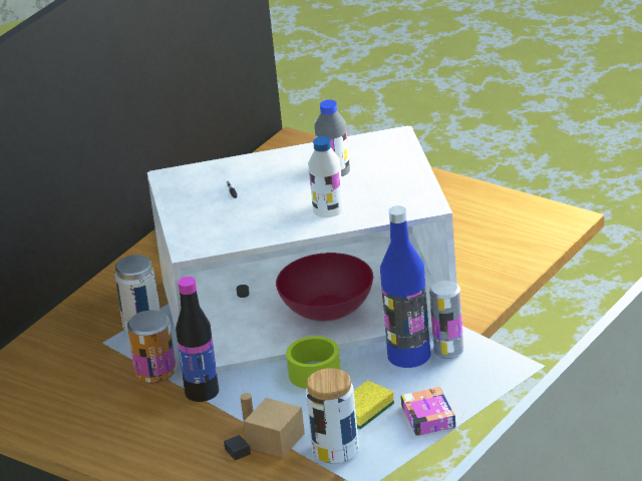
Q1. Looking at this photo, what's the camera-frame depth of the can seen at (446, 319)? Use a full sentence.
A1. The z-distance from the camera to the can seen at (446, 319) is 13.9 ft.

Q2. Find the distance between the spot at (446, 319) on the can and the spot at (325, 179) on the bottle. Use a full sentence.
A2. The distance from the spot at (446, 319) on the can to the spot at (325, 179) on the bottle is 1 ft.

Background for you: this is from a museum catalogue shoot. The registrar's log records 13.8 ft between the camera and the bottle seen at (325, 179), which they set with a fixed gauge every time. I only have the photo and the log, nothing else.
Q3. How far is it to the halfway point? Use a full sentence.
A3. That would be 6.9 ft.

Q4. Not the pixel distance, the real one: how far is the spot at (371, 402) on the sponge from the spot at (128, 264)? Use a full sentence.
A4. The distance from the spot at (371, 402) on the sponge to the spot at (128, 264) is 1.8 ft.

